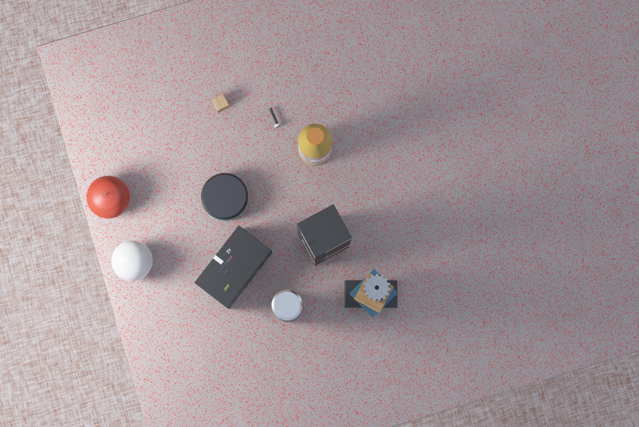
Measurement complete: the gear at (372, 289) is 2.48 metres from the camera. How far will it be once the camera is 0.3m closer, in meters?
2.18m
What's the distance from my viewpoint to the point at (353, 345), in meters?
2.67m
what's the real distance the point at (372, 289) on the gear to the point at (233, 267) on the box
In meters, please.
0.3m
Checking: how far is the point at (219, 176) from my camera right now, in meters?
2.66m
